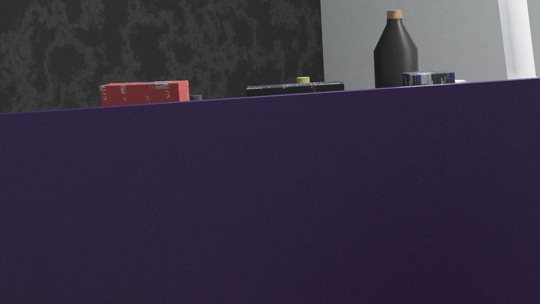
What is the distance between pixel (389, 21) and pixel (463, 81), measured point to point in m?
0.55 m
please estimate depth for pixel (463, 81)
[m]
2.32 m
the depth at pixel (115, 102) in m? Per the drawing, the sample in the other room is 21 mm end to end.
1.81 m
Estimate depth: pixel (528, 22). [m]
2 m
